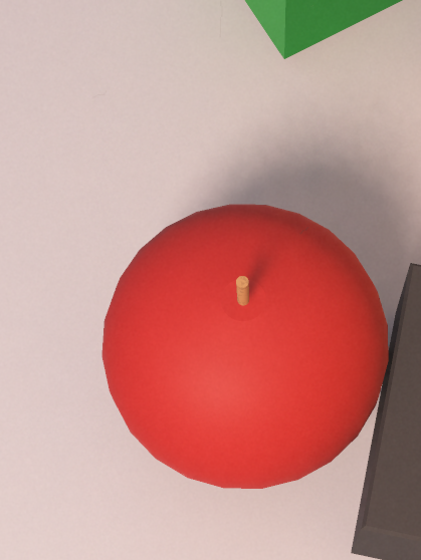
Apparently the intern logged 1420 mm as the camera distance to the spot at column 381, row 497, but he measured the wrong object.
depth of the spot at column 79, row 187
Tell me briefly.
Approximately 324 mm.

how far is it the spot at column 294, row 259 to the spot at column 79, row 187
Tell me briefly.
Straight line: 92 mm.

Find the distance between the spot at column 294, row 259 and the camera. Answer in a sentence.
It's about 251 mm away.

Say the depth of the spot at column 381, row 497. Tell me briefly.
Maybe 254 mm.

